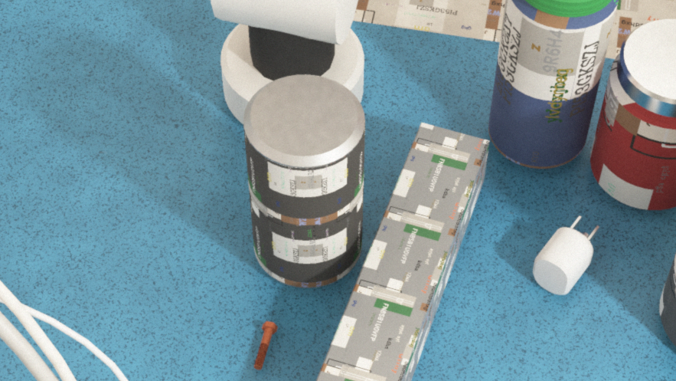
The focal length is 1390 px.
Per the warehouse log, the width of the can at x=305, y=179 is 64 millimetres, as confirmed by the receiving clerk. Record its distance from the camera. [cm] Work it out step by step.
Real size = 6.4 cm (from the question)
Edges: (248, 181), (363, 181)
Apparent size = 363 - 248 = 115 px
Depth = focal length * real size / apparent size = 1390 * 6.4 / 115 = 77.4 cm
